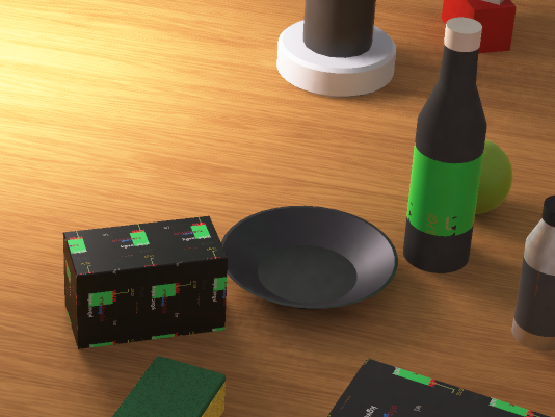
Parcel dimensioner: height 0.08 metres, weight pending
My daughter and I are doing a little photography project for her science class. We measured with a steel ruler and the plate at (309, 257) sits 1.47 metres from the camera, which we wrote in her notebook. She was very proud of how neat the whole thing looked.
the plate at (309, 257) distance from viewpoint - 1.47 metres
